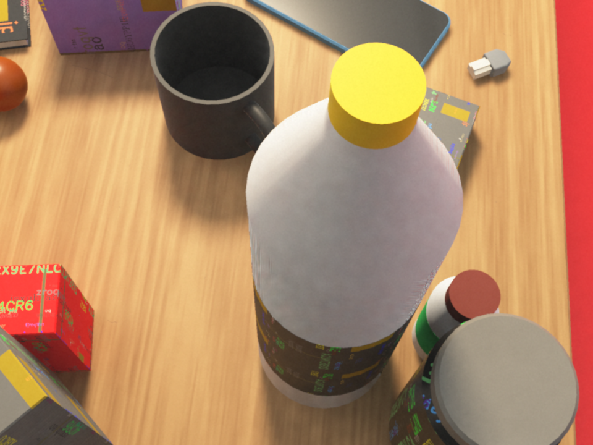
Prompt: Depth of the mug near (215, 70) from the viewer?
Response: 608 millimeters

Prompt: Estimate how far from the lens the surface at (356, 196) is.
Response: 268 millimeters

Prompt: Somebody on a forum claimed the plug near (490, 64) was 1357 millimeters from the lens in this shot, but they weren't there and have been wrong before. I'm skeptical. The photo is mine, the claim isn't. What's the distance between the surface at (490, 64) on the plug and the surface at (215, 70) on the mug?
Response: 215 millimeters

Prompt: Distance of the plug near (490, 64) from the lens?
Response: 609 millimeters

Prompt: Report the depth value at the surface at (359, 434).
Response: 504 millimeters

